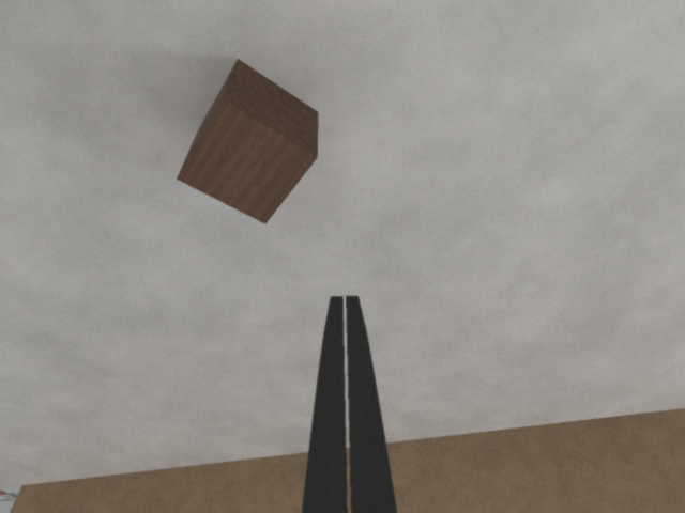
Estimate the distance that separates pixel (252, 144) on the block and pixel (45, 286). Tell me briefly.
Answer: Around 9 inches, point to point.
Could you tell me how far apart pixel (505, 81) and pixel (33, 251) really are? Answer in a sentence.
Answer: They're about 12.4 inches apart.
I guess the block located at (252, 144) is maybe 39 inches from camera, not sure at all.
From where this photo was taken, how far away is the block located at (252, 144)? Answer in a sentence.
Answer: It's about 7.8 inches away.
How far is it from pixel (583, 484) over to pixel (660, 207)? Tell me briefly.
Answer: 15.7 inches or so.
